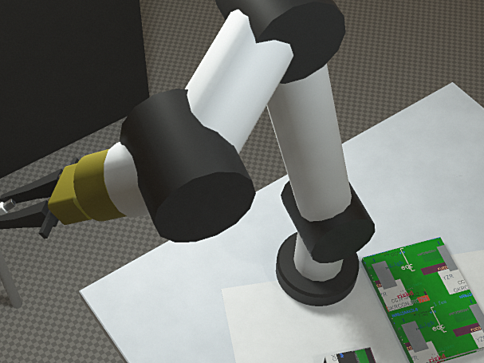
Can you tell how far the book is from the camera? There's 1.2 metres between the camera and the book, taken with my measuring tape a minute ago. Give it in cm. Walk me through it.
Distance from the camera = 120.0 cm (from the question)
So the depth is 120.0 cm.
